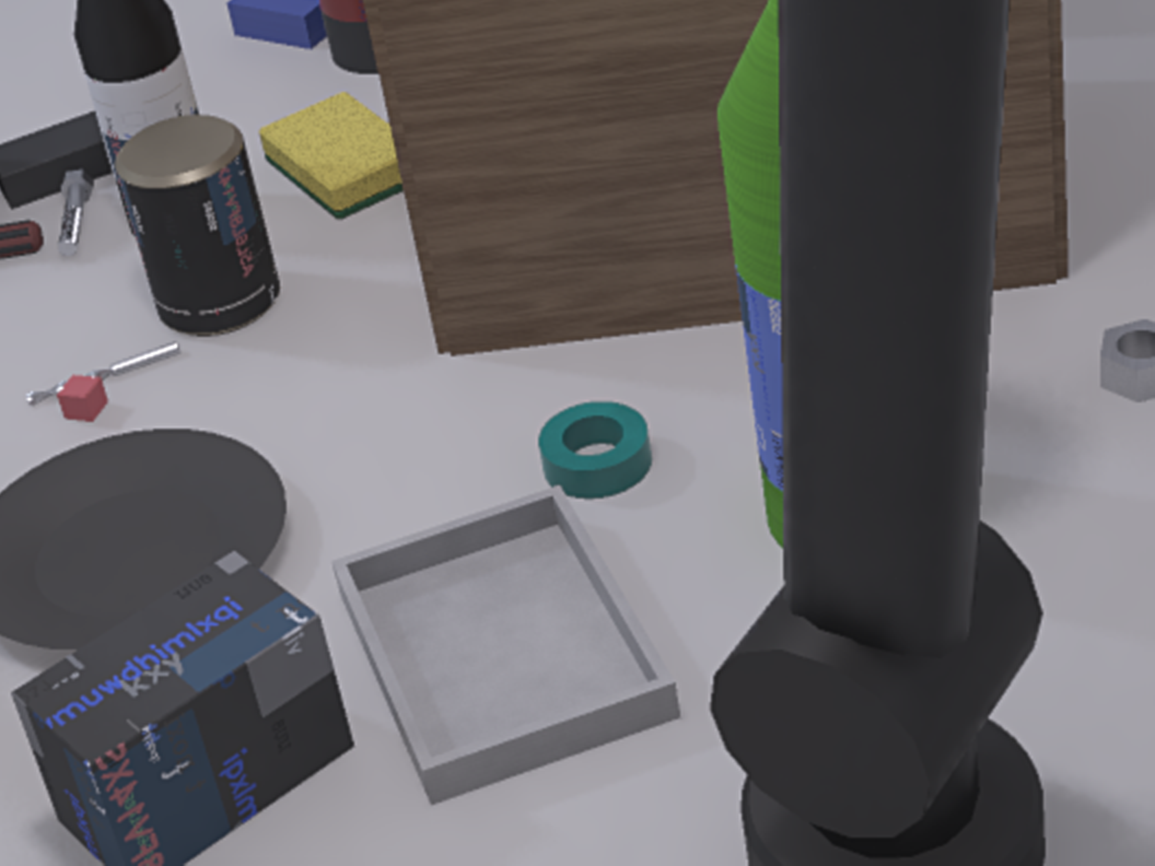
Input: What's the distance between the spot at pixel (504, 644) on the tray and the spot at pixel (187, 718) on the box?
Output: 17.8 centimeters
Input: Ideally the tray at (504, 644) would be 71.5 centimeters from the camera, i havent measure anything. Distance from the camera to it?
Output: 116.2 centimeters
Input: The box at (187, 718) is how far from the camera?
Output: 105.1 centimeters
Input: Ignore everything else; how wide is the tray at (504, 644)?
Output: 12.2 centimeters
